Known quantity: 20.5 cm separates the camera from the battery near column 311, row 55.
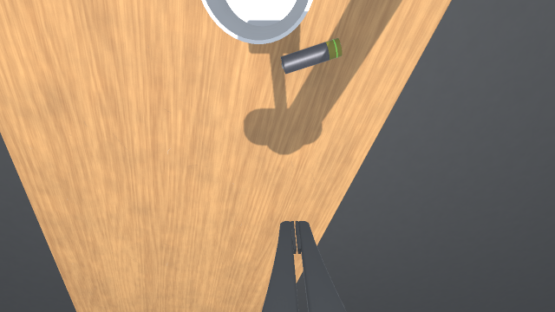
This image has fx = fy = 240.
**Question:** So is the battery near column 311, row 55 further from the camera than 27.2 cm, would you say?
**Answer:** No

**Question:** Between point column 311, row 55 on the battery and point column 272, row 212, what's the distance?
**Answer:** 20.7 cm

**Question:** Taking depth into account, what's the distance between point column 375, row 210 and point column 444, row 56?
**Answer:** 66.5 cm

